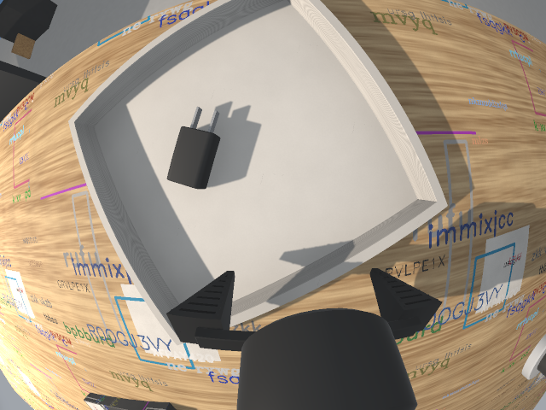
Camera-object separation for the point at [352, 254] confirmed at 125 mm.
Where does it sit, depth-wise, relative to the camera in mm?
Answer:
125 mm
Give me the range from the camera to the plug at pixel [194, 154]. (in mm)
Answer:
Around 131 mm
